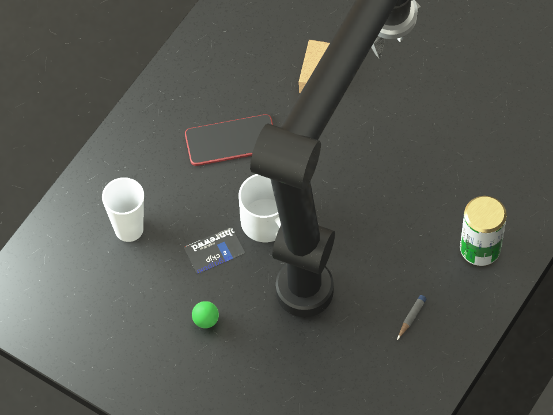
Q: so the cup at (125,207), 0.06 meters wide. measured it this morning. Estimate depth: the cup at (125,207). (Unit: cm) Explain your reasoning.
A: Actual size ≈ 6.0 cm (given)
Opposite edges: (106, 209), (143, 209)
Size in the image = 143 − 106 = 37 px
Focal length ≈ 1990 px
Depth = focal length × actual size ÷ size in the image = 1990 × 6.0 ÷ 37 = 322.7 cm
